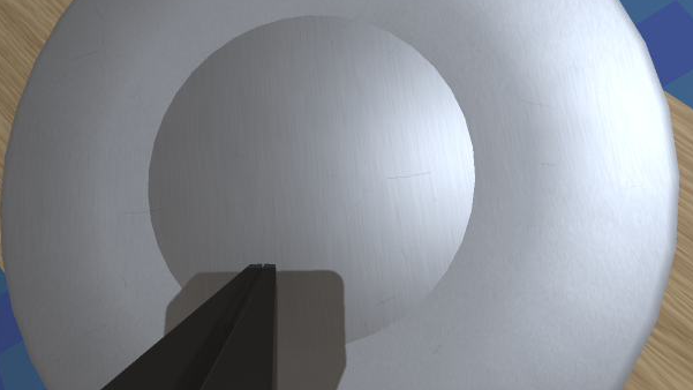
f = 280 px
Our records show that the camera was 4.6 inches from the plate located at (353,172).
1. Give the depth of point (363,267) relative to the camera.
4.4 inches
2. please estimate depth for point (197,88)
5.1 inches
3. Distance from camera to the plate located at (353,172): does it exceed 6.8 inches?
no
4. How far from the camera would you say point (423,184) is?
4.4 inches
